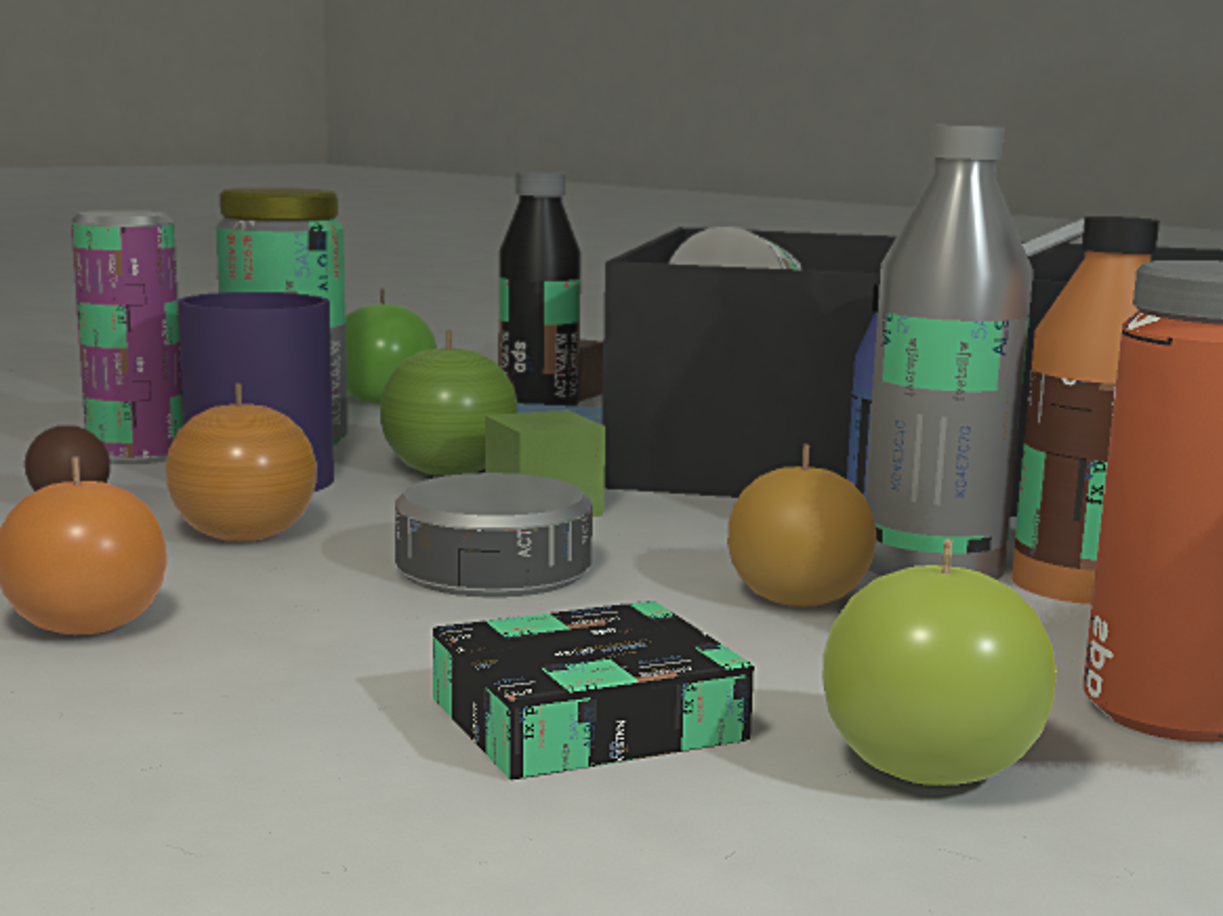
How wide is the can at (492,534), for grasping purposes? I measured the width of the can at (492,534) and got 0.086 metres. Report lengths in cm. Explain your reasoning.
Physical span = 8.6 cm, as given
There's nothing to calculate: the width is 8.6 cm.
